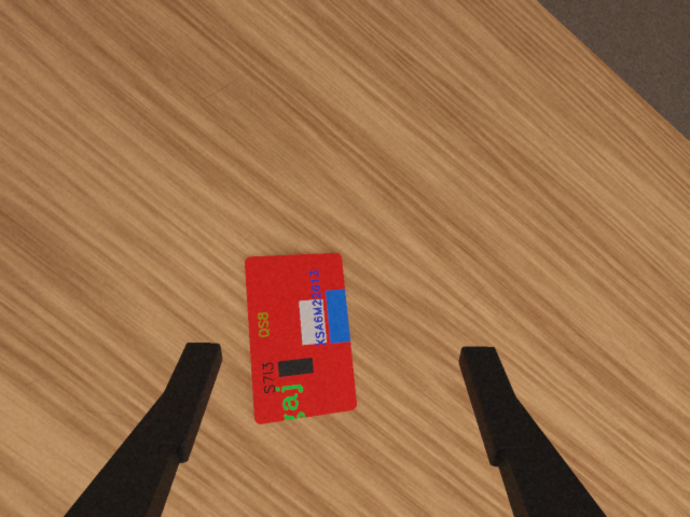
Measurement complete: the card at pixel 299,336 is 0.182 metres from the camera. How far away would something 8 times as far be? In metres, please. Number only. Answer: 1.456
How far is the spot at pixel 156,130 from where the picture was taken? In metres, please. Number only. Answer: 0.184
